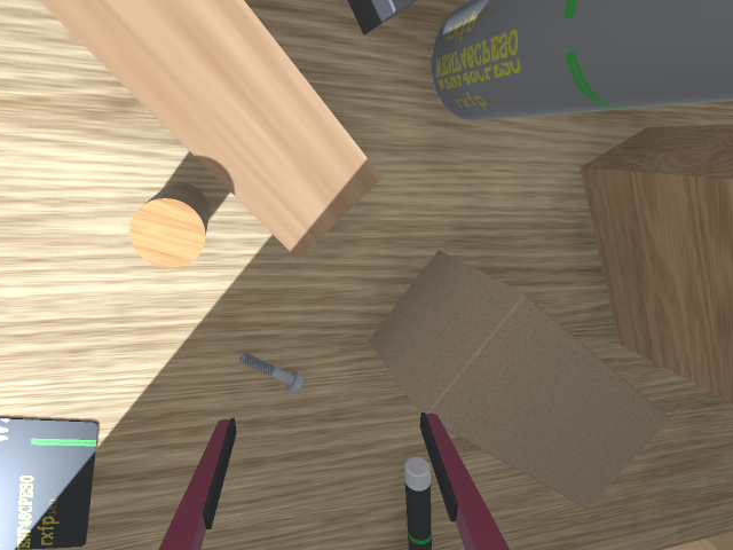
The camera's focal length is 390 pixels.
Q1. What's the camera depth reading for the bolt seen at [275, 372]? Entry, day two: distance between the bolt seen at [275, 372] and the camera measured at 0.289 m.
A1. The answer is 0.289 m.

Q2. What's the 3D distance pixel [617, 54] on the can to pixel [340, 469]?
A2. I get 0.345 m.

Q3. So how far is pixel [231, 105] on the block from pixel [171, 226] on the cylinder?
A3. 0.064 m

